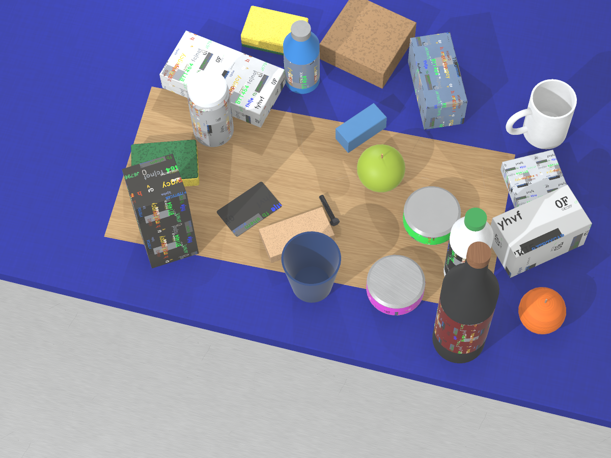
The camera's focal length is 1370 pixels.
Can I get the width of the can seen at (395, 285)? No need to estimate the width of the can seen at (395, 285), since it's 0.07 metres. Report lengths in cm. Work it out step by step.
Actual span ≈ 7.0 cm (given)
There's nothing to calculate: the width is 7.0 cm.
